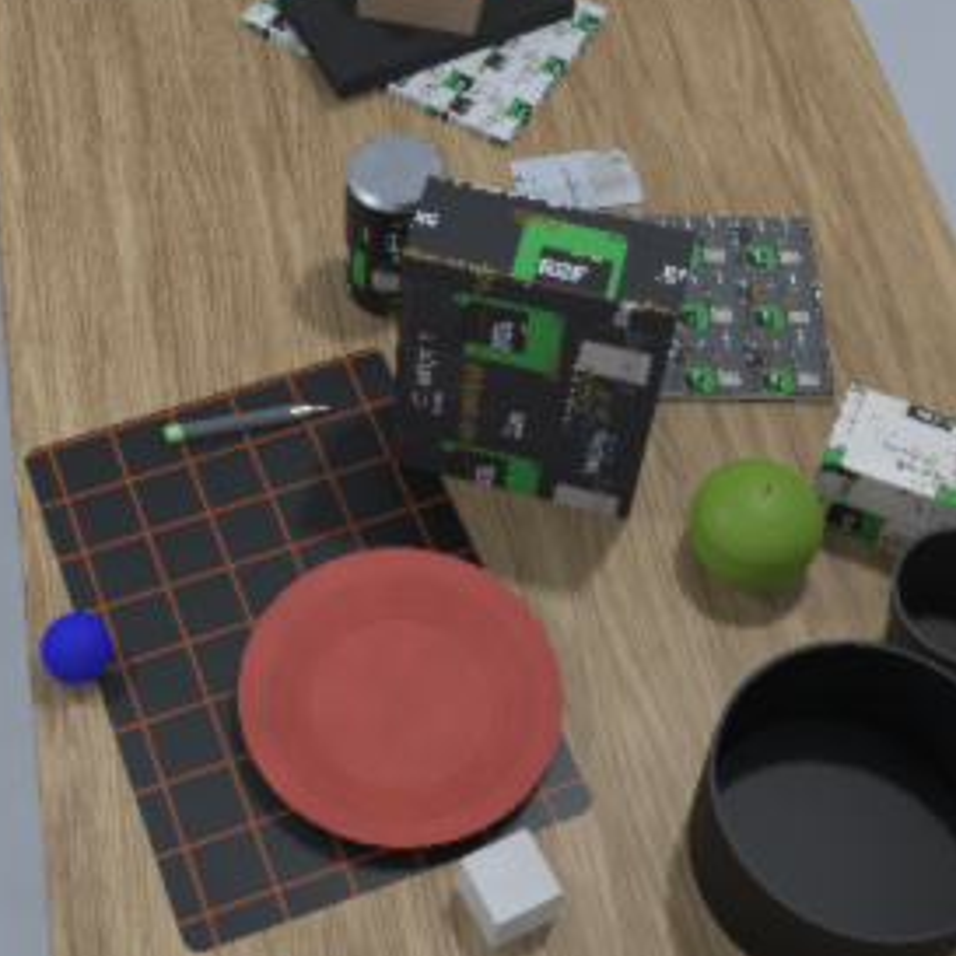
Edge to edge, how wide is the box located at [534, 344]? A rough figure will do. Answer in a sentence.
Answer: The width across the box located at [534, 344] works out to 15cm.
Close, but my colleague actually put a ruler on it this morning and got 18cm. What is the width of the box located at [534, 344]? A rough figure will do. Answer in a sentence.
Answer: Measured across, the box located at [534, 344] comes to 18cm.
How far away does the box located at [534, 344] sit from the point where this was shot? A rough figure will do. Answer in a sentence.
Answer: The distance from the camera to the box located at [534, 344] is 132cm.
